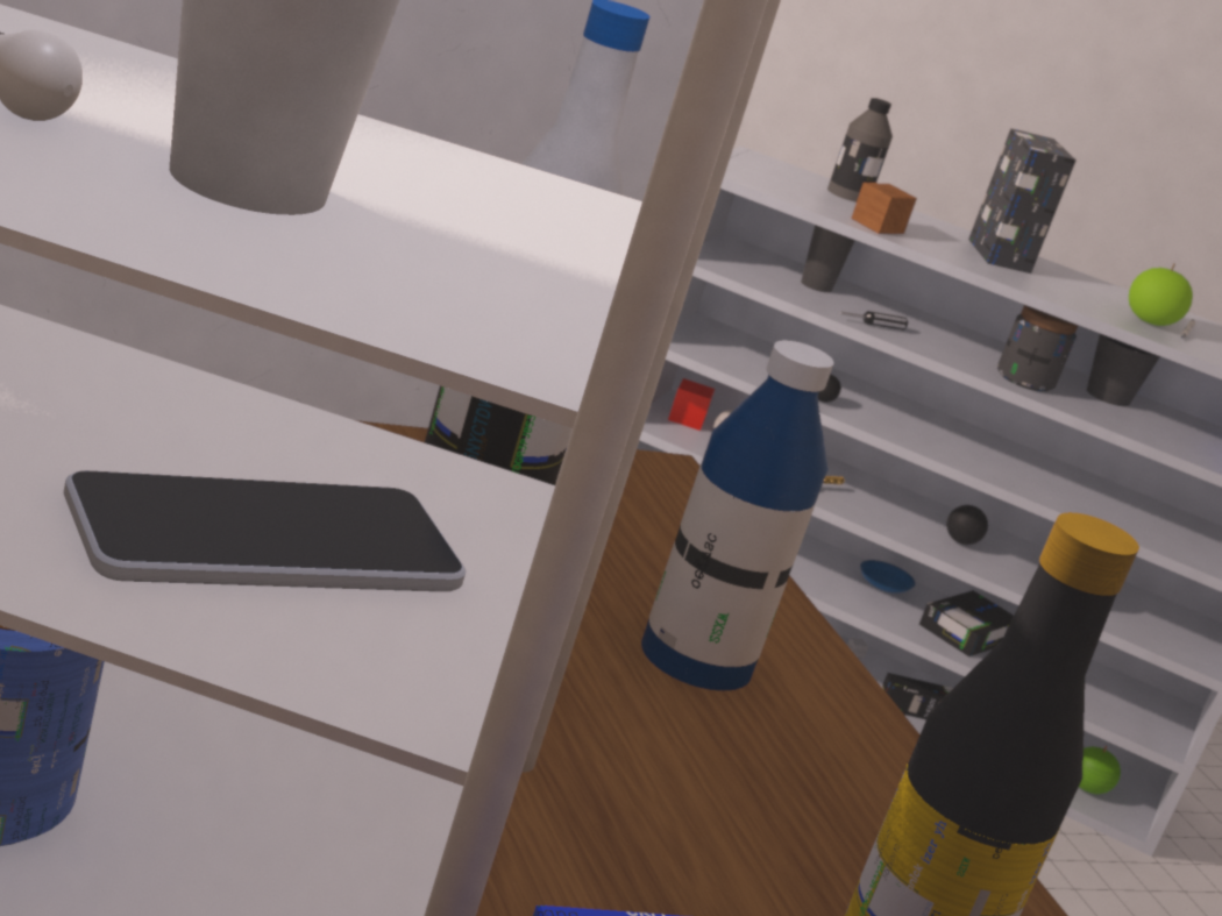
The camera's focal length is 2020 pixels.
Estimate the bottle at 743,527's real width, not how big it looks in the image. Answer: 0.059m
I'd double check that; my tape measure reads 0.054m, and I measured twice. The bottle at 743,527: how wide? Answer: 0.054m
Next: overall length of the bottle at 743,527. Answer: 0.168m
